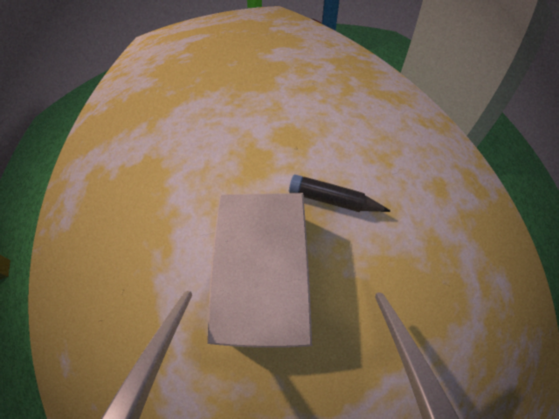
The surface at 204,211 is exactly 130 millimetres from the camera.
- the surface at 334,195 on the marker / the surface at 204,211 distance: 79 millimetres
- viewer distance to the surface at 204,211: 130 millimetres
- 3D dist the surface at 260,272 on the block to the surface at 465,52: 1194 millimetres
